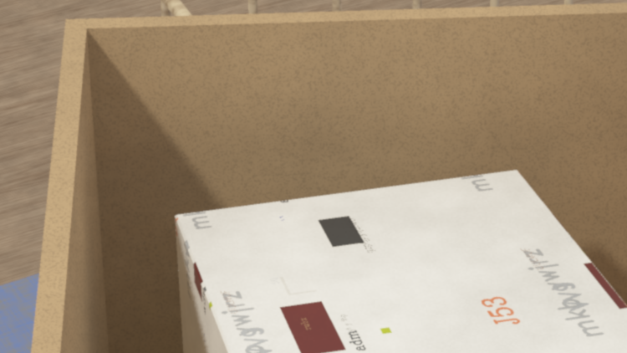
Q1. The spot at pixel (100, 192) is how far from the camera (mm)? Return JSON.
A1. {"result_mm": 734}

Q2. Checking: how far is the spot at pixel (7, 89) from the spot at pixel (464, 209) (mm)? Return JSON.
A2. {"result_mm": 2203}

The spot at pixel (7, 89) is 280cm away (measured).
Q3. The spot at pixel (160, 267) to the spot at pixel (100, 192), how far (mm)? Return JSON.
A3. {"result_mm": 45}

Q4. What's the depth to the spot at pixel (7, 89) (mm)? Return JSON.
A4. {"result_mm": 2800}

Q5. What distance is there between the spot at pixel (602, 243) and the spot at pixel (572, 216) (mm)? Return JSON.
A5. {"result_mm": 20}

